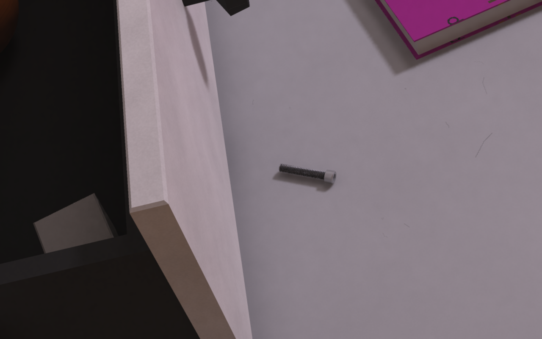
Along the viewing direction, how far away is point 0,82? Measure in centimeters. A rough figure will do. 53 cm
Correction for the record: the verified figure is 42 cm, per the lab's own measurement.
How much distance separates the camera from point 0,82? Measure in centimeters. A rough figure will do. 42 cm
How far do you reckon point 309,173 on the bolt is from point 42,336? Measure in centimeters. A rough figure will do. 13 cm
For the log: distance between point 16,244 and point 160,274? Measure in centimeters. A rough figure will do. 12 cm
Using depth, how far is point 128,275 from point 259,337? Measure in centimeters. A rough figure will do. 9 cm
